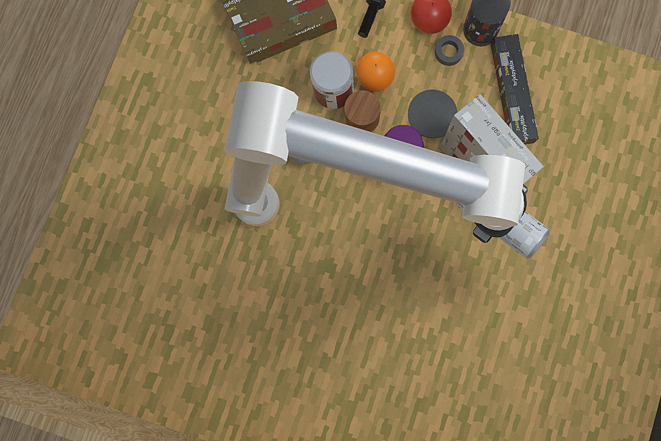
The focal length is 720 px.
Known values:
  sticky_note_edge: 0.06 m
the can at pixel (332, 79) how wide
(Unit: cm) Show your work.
Depth ≈ 123.3 cm
Edge pixels: (311, 81), (353, 79)
Span in pixels = √((353 − 311)² + (81 − 79)²) = 42 px
Physical span = depth × span in pixels ÷ focal length = 123.3 × 42 ÷ 720 = 7.2 cm
